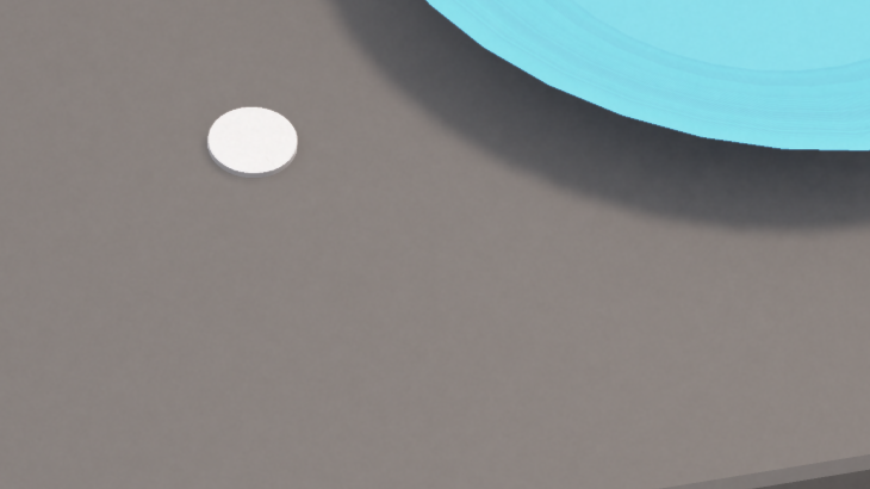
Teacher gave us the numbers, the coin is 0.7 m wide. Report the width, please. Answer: That 0.7 m doesn't fit this picture. I'd estimate 0.7 inches.
